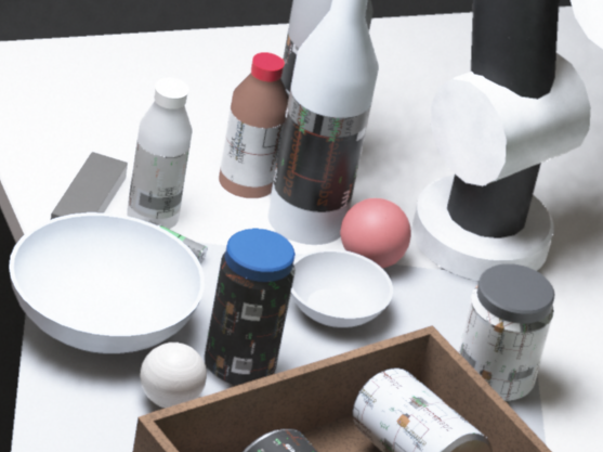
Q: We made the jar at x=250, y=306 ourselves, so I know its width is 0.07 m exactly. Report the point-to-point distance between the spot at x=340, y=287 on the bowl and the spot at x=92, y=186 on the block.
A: 0.28 m.
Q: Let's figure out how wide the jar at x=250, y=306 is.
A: 0.07 m.
